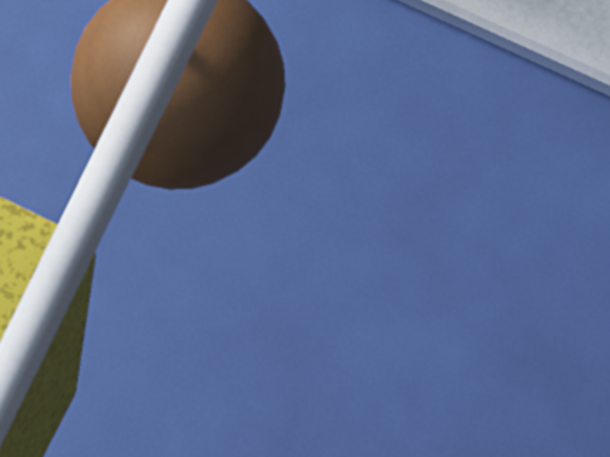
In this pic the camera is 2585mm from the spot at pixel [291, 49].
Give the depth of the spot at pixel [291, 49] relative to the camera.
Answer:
2585mm
